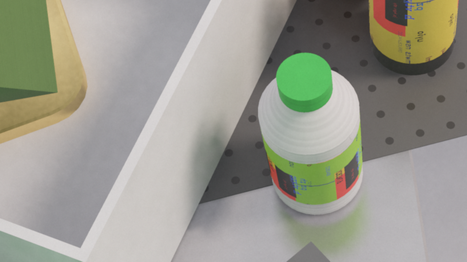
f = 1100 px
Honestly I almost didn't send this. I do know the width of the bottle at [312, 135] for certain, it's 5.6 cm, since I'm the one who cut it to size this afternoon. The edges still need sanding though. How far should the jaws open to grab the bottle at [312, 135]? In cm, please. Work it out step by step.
True span = 5.6 cm (your figure)
So the width is 5.6 cm.
